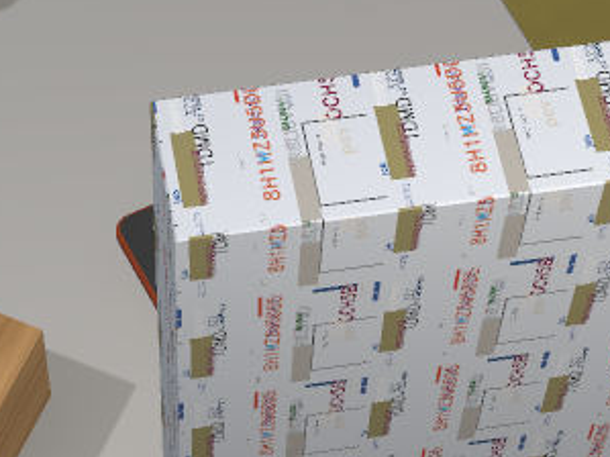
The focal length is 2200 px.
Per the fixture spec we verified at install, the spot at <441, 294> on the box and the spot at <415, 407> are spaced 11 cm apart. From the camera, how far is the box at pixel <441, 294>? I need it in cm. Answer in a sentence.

That's 101 cm.

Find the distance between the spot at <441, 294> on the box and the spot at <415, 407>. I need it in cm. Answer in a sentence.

I get 11 cm.

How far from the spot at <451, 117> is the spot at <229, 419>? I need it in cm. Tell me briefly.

Straight line: 21 cm.

